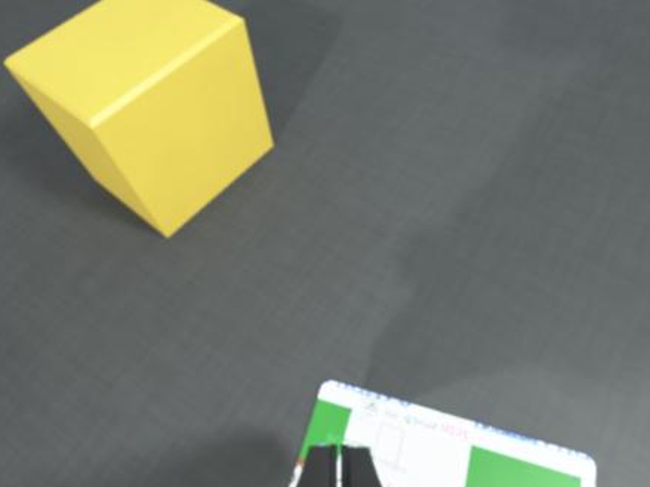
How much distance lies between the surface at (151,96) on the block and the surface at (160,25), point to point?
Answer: 3 centimeters
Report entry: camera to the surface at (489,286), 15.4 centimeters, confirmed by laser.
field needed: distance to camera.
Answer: 15.4 centimeters
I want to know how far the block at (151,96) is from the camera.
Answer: 13.8 centimeters
